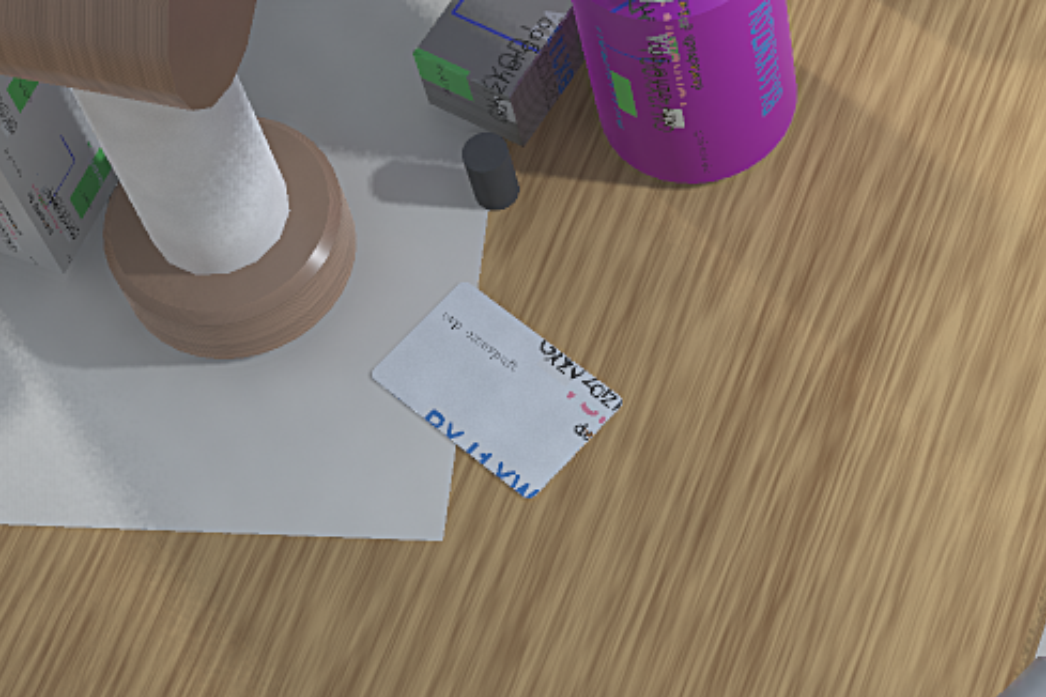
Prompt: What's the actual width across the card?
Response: 5.2cm

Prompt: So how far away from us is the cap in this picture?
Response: 107.7cm

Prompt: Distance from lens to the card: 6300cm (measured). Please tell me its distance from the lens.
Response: It looks closer to 106.7cm, so I'd double-check that 6300cm.

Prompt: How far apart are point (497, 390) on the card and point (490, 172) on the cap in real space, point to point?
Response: 8.5cm

